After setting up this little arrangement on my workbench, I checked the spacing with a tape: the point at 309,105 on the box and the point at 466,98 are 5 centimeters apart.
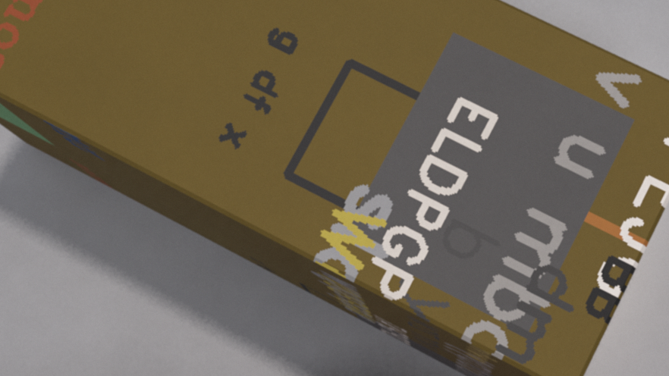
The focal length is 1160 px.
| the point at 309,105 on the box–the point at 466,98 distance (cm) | 5 |
